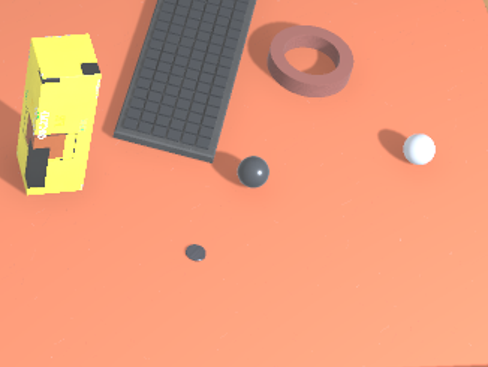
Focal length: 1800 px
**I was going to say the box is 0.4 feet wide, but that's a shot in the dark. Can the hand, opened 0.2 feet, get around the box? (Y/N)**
N

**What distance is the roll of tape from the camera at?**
7.8 feet

